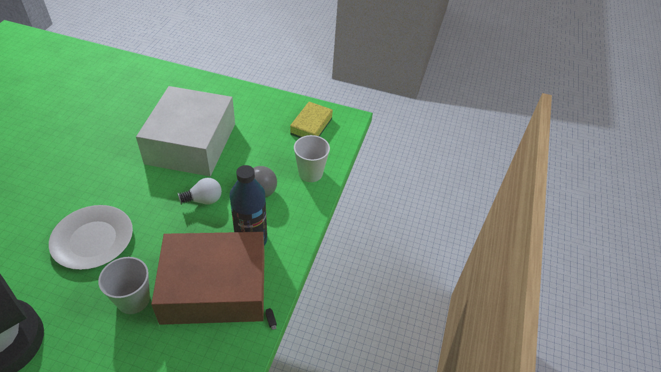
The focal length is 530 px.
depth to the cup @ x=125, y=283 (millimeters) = 925
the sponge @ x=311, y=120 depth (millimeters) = 1220
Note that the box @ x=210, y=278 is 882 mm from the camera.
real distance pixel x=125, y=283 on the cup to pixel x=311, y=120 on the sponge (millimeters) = 538
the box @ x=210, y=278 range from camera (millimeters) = 882
